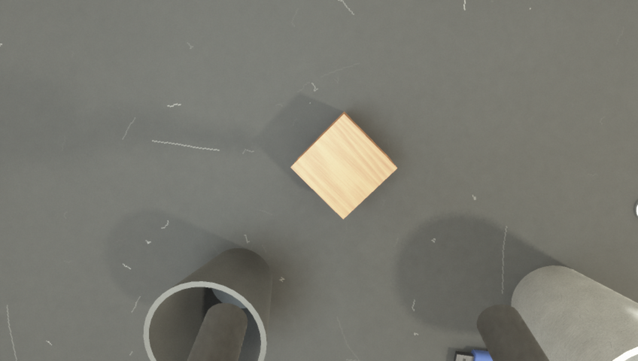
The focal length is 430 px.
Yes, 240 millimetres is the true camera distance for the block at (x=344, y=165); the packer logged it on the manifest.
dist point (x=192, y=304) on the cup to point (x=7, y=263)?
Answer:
151 millimetres
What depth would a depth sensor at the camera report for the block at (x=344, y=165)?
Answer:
240 millimetres
